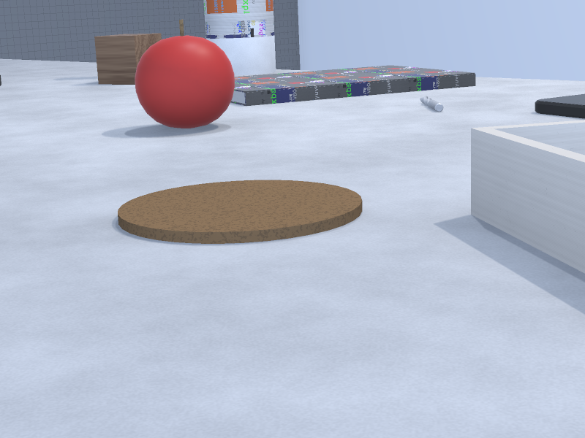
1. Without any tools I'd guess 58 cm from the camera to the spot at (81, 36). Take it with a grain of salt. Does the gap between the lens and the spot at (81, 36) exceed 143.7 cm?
Yes.
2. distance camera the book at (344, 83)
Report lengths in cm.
Roughly 76 cm.
